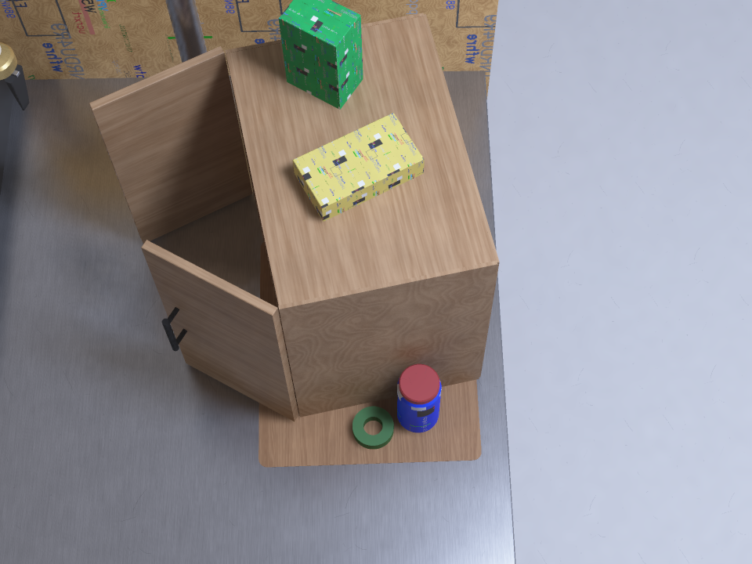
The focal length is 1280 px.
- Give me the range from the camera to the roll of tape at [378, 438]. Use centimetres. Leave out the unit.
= 210
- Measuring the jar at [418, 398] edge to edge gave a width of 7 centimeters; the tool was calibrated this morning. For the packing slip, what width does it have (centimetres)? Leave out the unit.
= 7
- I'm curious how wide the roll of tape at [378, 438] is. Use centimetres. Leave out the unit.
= 7
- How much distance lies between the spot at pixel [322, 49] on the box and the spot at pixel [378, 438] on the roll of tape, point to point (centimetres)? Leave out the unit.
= 70
